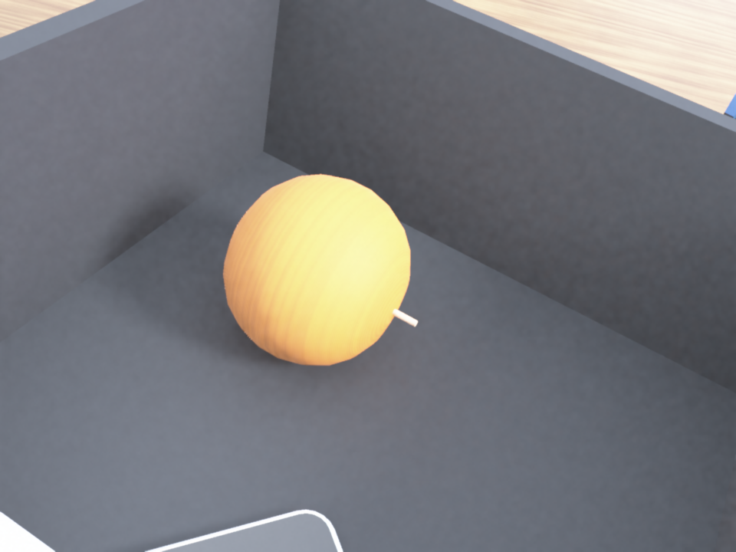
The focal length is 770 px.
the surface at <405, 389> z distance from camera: 13in
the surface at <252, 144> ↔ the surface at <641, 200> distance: 8in
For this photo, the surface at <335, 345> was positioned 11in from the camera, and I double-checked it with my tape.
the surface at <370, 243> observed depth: 11in
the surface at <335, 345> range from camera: 11in
